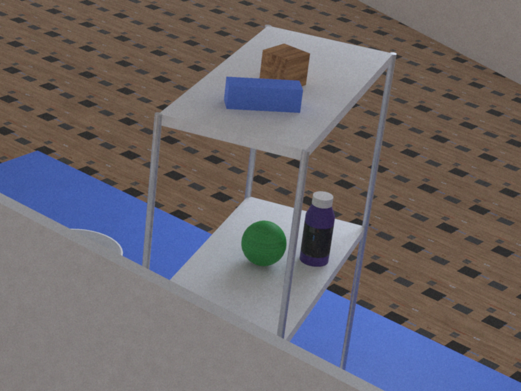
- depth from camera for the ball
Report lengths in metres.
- roughly 2 m
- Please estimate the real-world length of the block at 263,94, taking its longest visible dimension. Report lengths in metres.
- roughly 0.1 m
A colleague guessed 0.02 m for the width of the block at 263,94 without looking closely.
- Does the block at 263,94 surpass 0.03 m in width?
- yes
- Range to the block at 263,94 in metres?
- roughly 1.81 m
